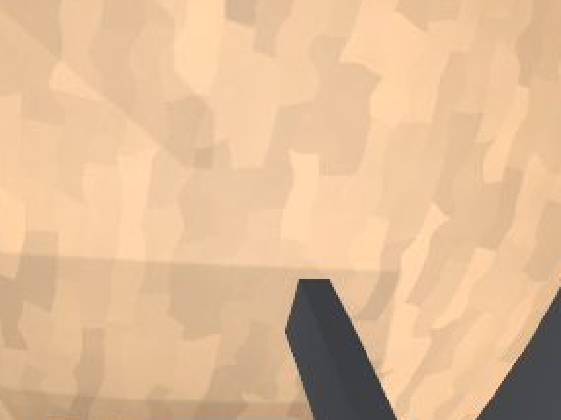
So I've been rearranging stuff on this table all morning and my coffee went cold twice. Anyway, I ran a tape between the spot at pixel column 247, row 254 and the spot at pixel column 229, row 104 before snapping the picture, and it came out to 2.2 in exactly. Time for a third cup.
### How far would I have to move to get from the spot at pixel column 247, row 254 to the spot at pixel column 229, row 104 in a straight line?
2.2 in

